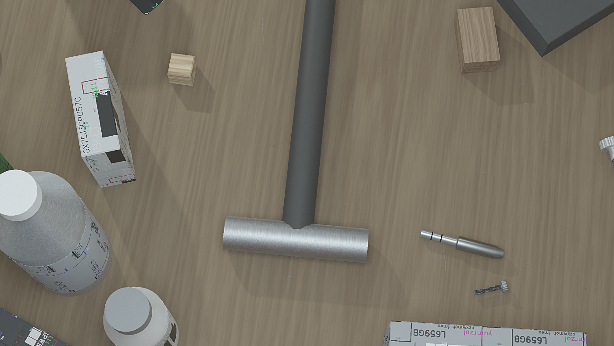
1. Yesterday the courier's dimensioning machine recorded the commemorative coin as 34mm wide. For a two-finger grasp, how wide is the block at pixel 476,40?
32mm
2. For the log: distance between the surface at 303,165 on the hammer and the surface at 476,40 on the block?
177mm
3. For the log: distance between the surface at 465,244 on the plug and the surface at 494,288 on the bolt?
40mm
